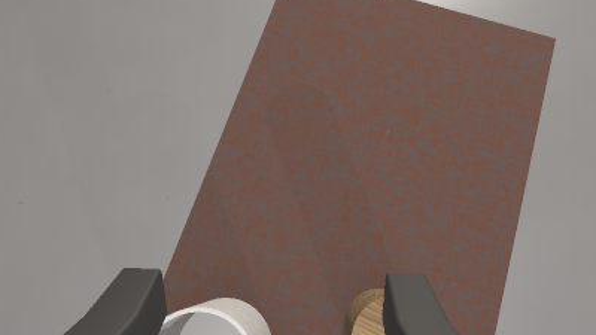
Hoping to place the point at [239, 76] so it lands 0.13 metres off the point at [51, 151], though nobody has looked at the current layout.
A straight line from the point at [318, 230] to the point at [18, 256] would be 0.271 metres long.
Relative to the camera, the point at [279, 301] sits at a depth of 0.395 metres.
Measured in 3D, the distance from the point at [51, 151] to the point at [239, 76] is 0.193 metres.
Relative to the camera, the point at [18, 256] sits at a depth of 0.417 metres.
